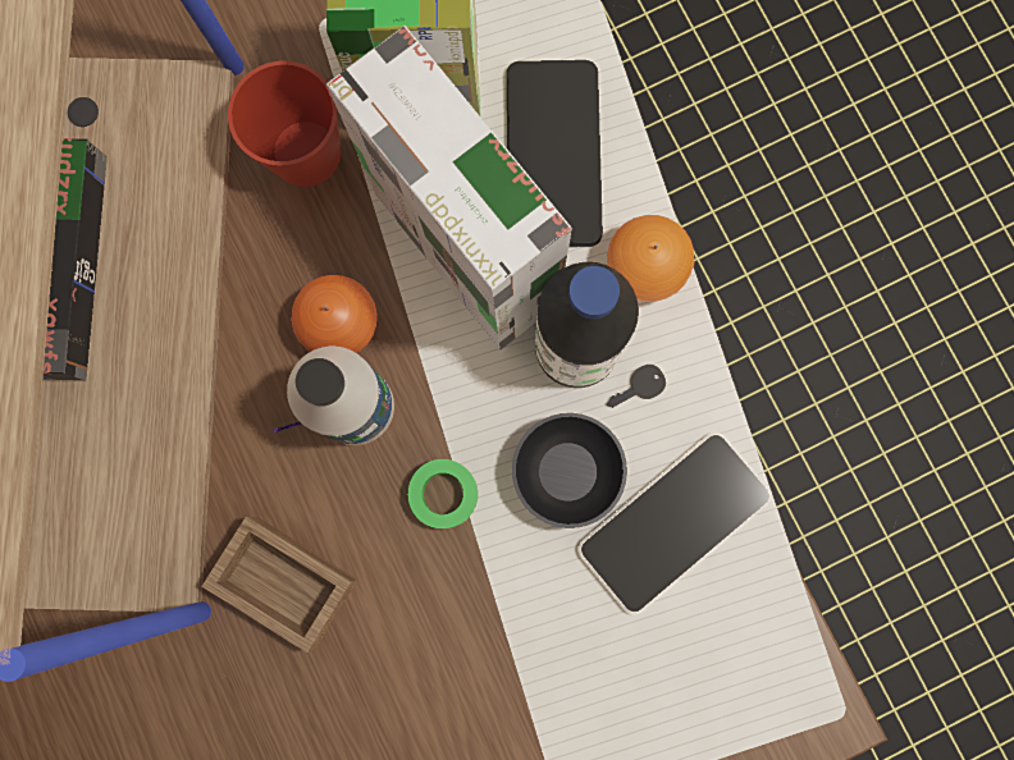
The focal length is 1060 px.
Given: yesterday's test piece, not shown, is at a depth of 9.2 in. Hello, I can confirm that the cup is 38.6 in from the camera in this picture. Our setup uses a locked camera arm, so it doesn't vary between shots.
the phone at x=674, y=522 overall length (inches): 6.5
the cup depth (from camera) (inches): 38.6
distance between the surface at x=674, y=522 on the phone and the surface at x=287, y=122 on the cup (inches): 20
